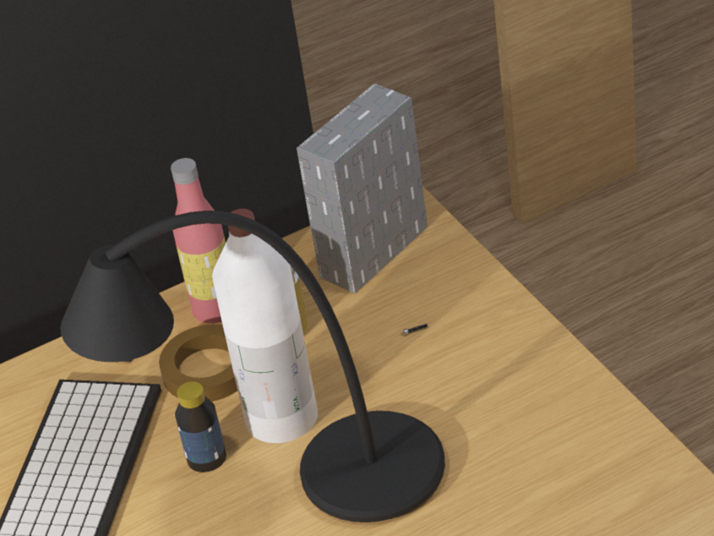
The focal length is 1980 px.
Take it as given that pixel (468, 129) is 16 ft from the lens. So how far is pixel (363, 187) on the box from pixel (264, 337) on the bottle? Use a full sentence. The straight-line distance between pixel (363, 187) on the box and pixel (264, 337) on the bottle is 1.2 ft.
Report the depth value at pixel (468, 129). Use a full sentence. Relative to the camera, pixel (468, 129) sits at a depth of 16 ft.
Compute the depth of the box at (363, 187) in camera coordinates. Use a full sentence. The range from the camera to the box at (363, 187) is 9.4 ft.
